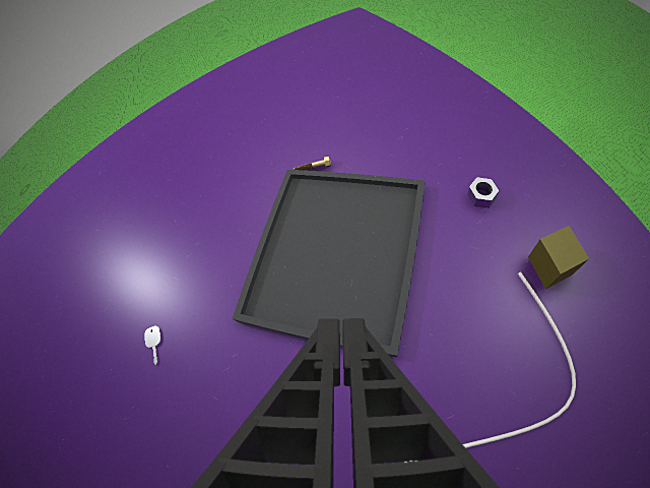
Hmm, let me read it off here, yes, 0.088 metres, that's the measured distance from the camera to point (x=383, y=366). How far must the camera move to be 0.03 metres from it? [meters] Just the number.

0.058

